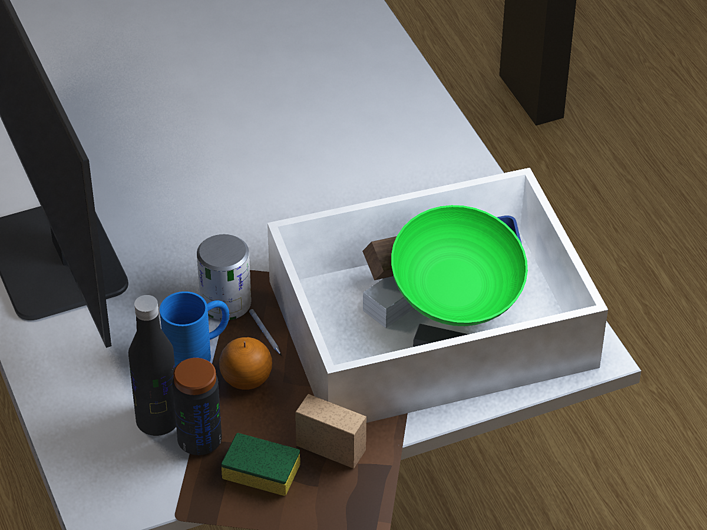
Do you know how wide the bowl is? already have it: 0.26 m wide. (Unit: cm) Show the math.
Real size ≈ 26.0 cm (from the question)
Answer: 26.0 cm
